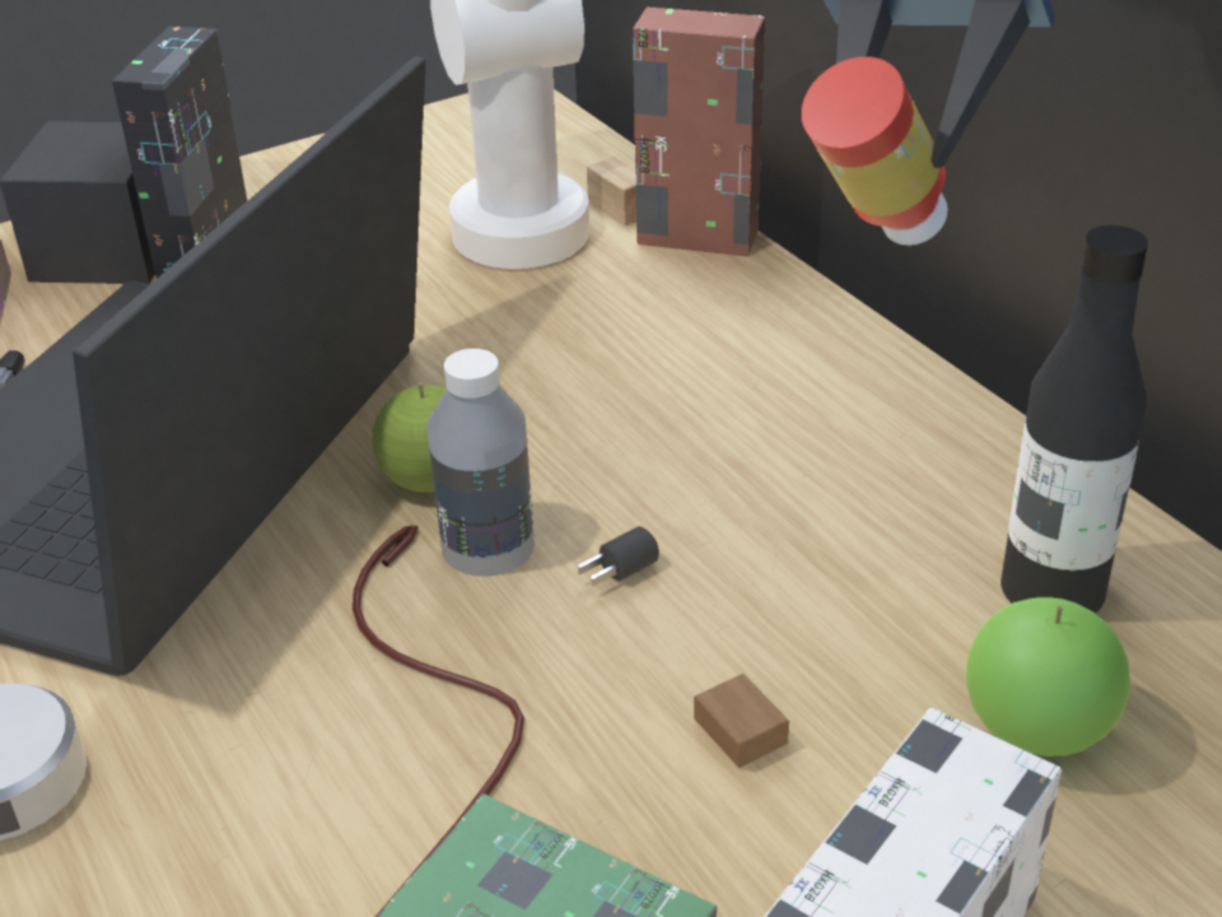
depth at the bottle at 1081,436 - 33 inches.
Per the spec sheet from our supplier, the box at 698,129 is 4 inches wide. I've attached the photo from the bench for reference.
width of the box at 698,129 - 4 inches.
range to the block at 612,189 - 56 inches.
